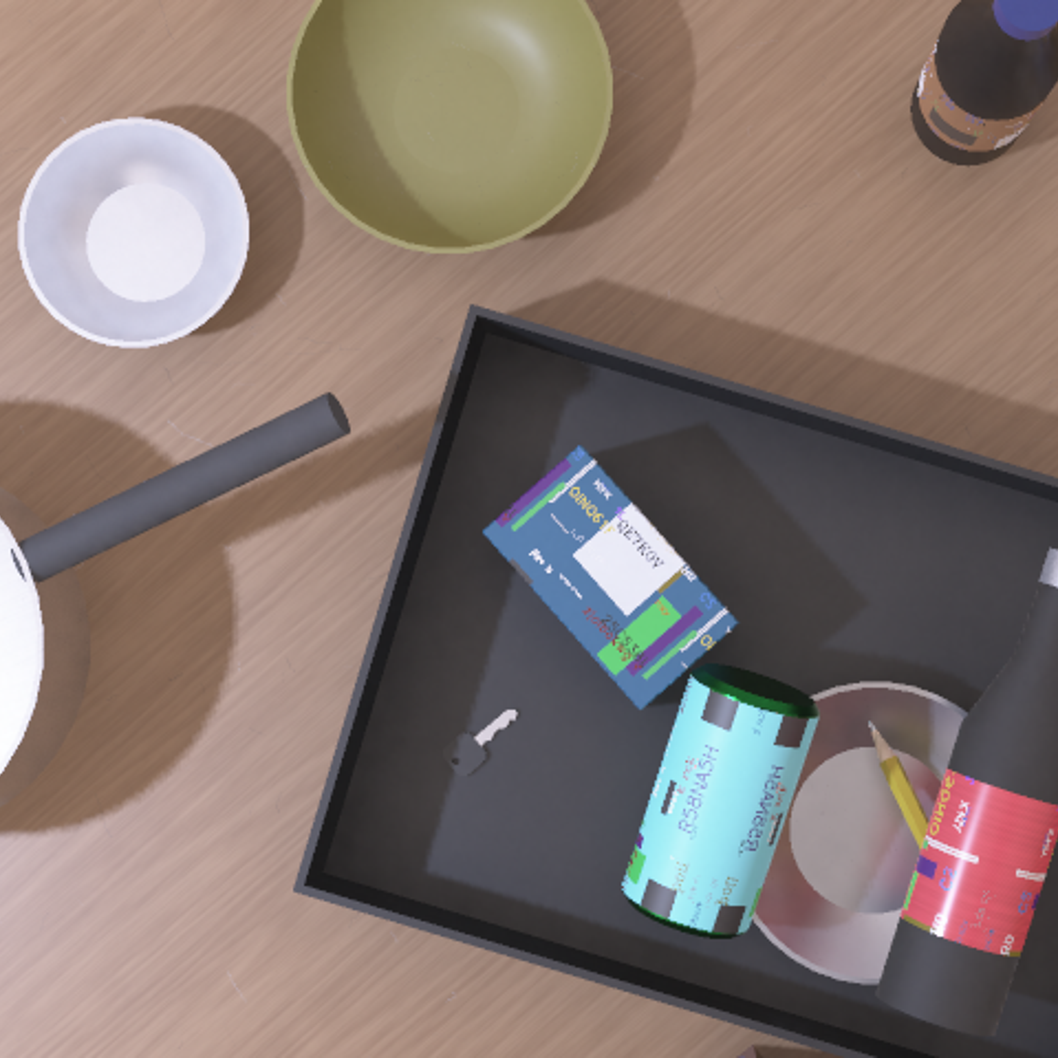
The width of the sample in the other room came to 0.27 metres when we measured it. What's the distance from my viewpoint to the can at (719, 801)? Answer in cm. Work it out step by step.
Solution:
Physical size ≈ 6.4 cm
Opposite edges: (657, 781), (783, 823)
Size in pixels = √((783 − 657)² + (823 − 781)²) = 133 px
Focal length ≈ 2560 px
Distance from the camera = focal length × physical size ÷ size in pixels = 2560 × 6.4 ÷ 133 = 123.2 cm
